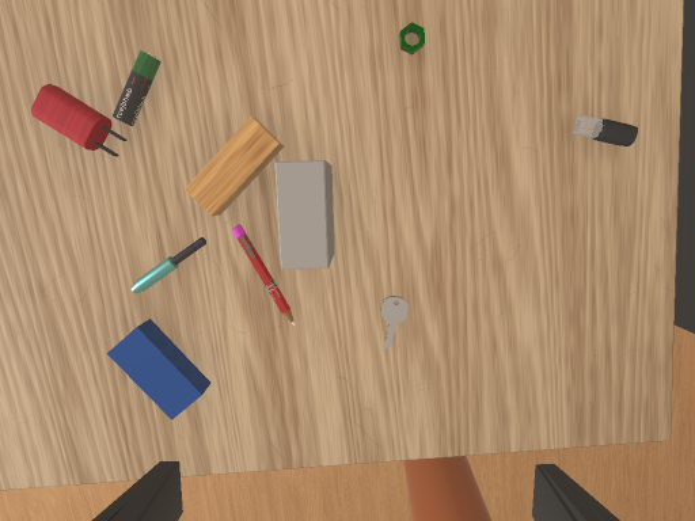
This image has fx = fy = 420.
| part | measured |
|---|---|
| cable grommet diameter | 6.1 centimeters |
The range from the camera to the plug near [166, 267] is 31.6 centimeters.
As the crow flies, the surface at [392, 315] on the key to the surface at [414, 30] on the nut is 20.2 centimeters.
